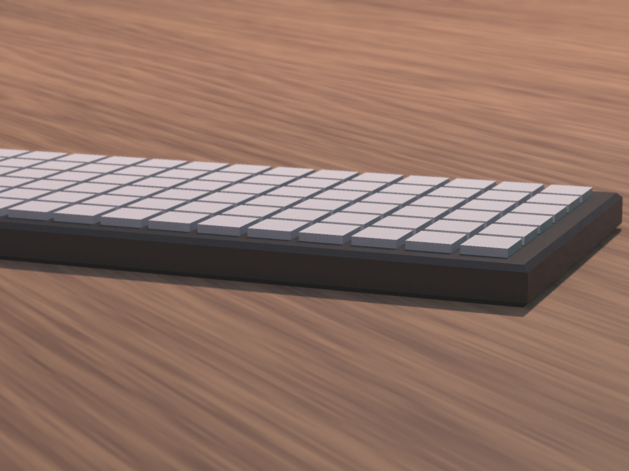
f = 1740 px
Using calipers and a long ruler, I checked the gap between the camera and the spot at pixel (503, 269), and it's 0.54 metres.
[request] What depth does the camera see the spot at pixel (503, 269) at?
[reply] 0.54 metres
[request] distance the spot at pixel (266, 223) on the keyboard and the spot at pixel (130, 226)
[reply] 0.048 metres
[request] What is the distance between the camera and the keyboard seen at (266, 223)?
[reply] 0.59 metres
